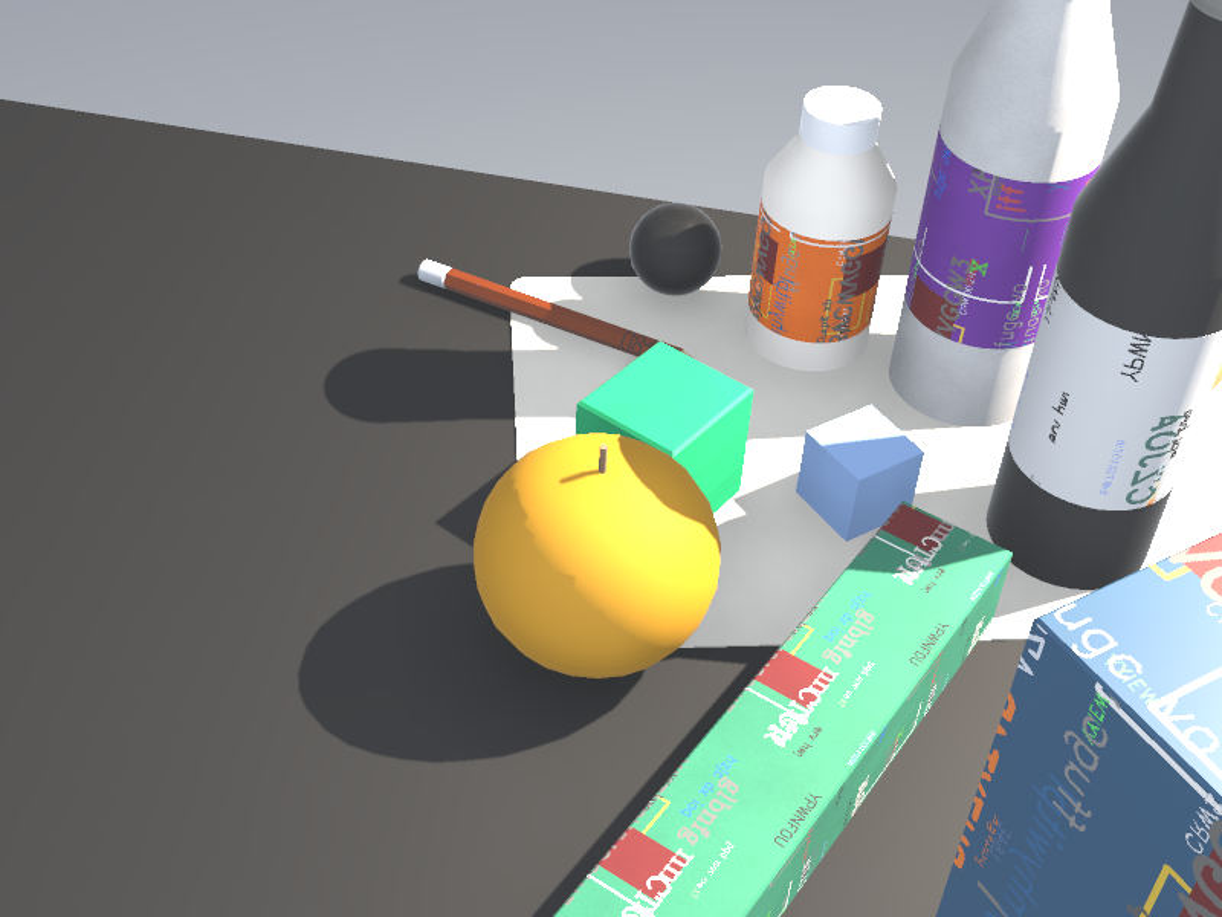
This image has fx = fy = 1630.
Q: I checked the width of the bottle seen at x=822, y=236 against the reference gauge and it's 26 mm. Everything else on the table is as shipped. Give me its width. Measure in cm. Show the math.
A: Physical size ~ 2.6 cm (your figure)
So the width is 2.6 cm.
